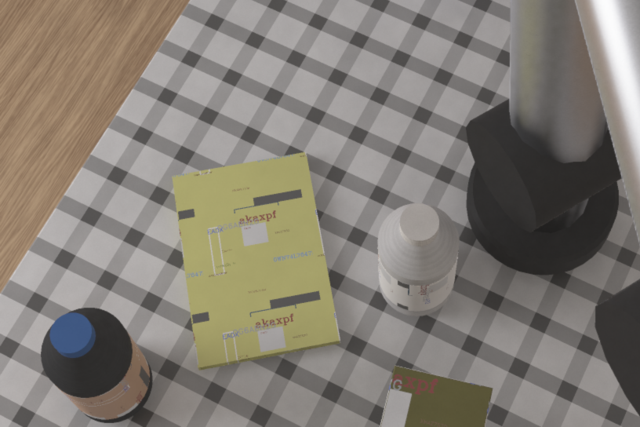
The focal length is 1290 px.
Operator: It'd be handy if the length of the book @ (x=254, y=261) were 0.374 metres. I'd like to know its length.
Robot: about 0.175 metres
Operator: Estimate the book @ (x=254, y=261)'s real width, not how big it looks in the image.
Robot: about 0.119 metres
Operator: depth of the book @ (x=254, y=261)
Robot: about 1.105 metres
